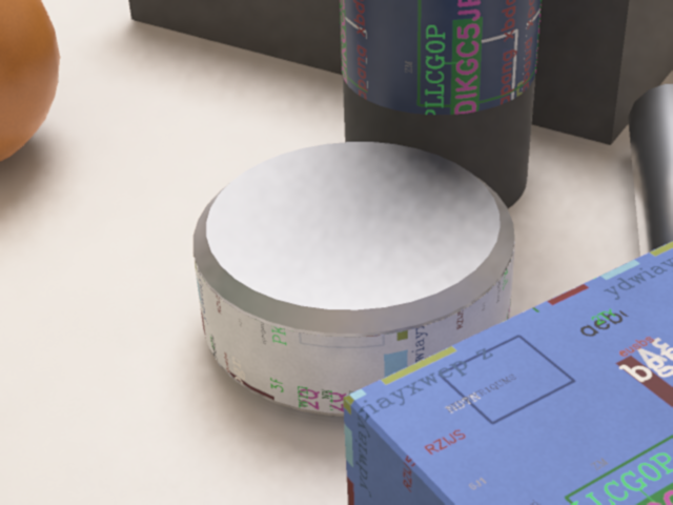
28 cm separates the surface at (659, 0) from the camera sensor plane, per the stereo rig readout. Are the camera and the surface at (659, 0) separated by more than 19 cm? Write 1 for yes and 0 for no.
1
